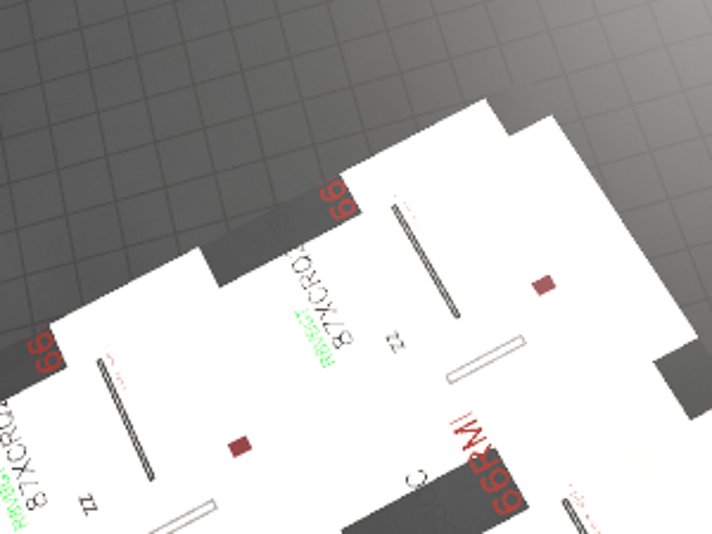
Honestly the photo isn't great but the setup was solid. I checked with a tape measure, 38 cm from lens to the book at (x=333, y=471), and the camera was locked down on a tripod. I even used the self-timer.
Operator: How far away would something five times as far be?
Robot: 190 cm
